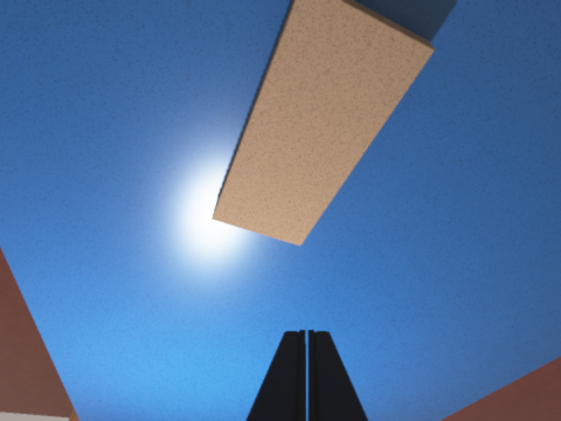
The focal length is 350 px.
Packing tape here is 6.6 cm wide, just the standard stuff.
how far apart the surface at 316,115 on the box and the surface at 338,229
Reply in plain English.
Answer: I get 16.4 cm.
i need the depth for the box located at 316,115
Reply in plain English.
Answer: 28.6 cm.
